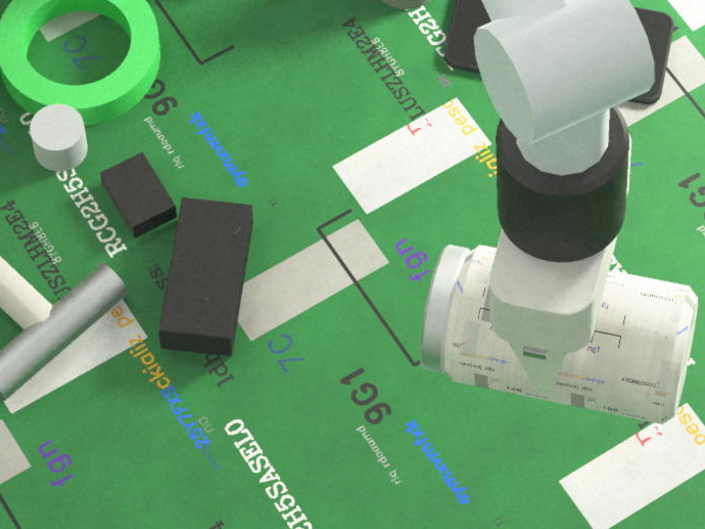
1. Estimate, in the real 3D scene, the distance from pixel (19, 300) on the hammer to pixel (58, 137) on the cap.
0.4 feet
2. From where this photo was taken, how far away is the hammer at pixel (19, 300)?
5.8 feet
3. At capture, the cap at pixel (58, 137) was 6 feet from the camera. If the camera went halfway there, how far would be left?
3 feet
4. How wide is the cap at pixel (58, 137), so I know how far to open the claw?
0.1 feet
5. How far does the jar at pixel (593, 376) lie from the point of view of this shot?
5 feet
